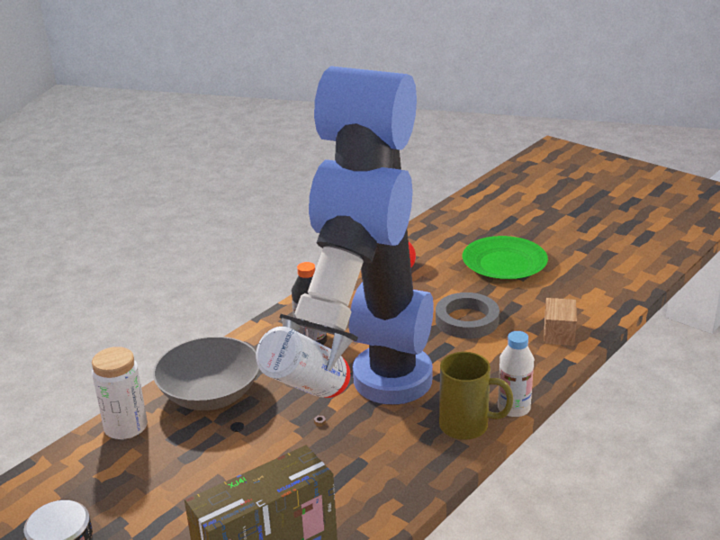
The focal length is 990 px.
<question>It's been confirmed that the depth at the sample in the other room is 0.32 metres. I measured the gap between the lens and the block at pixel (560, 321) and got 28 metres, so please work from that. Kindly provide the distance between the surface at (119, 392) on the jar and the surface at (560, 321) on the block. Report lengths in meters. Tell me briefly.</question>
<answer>approx 0.73 metres</answer>
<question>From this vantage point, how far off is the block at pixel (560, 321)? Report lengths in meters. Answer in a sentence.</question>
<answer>It looks closer to 1.66 metres, so I'd double-check that 28 metres.</answer>
